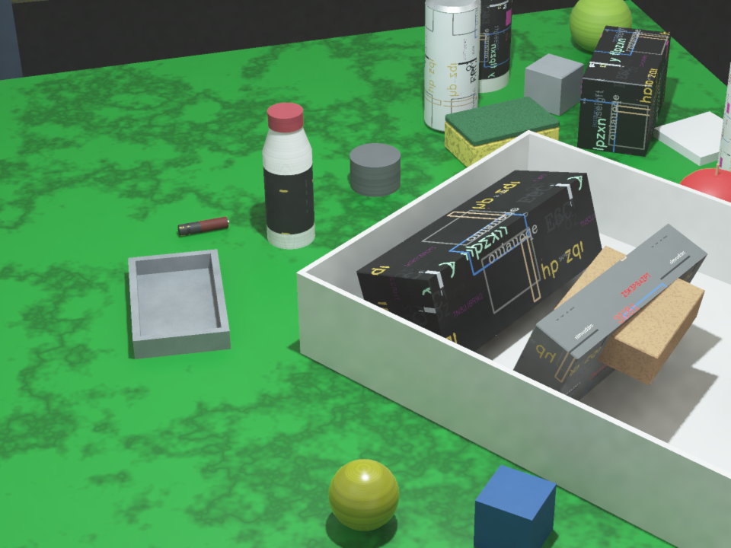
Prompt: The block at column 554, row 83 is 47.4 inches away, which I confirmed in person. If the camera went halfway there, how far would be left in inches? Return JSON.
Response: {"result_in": 23.7}

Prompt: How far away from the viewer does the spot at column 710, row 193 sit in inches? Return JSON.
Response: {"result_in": 39.9}

